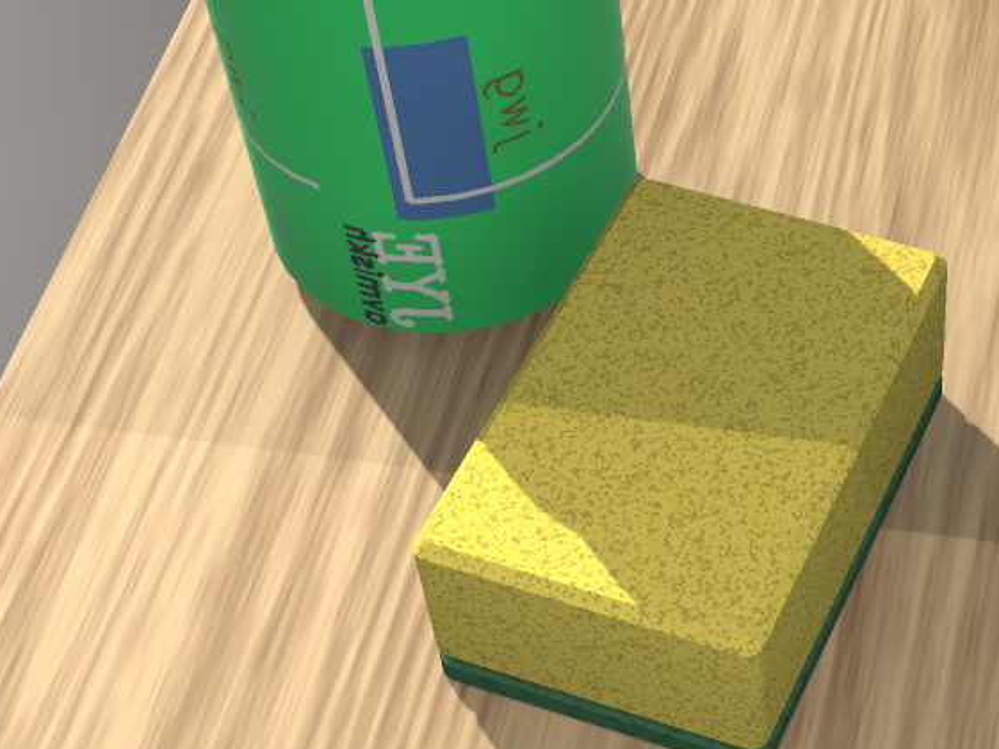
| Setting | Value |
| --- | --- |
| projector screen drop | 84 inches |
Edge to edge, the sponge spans 2.6 inches.
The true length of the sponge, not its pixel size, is 3.7 inches.
